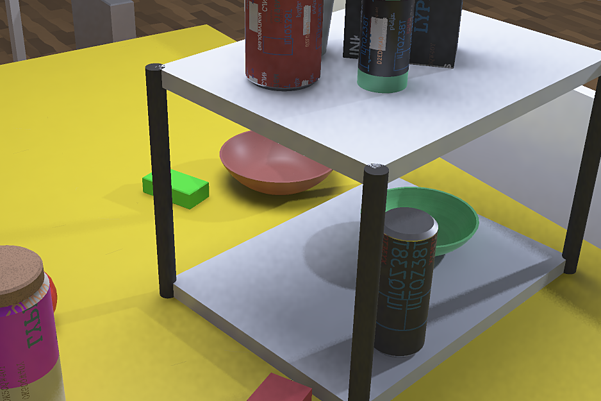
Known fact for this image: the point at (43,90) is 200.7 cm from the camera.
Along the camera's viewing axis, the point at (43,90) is 200.7 cm out.
